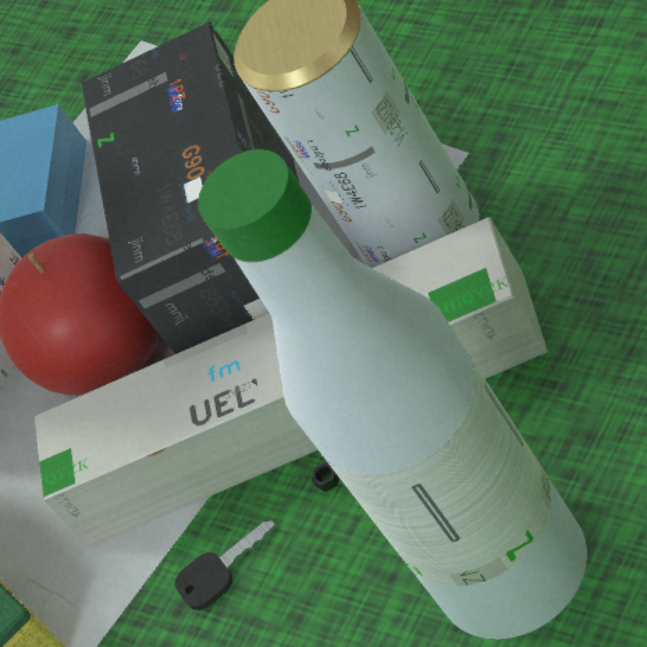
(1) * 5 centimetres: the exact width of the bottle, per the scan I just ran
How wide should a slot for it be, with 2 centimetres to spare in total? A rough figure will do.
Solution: 7 centimetres.
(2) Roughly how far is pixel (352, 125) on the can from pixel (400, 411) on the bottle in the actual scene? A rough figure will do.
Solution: Approx. 16 centimetres.
